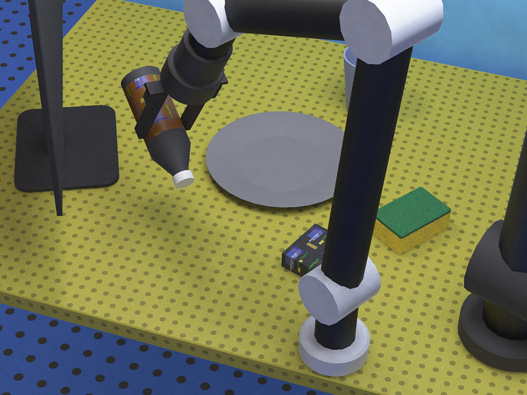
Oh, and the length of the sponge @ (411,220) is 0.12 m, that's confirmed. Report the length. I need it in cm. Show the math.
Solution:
True size = 12.0 cm (as stated)
So the length is 12.0 cm.
